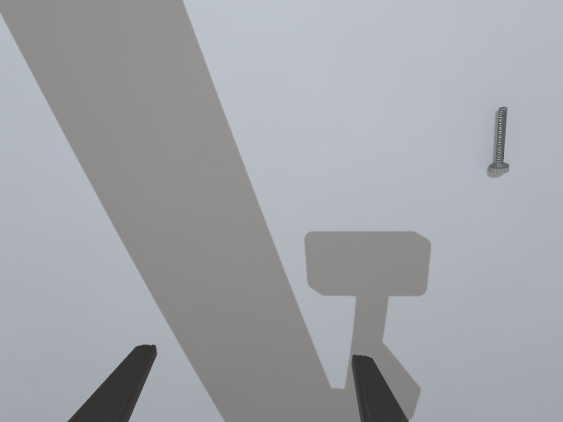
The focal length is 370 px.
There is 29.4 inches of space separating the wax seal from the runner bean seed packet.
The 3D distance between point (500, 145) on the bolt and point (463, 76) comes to 1.3 inches.
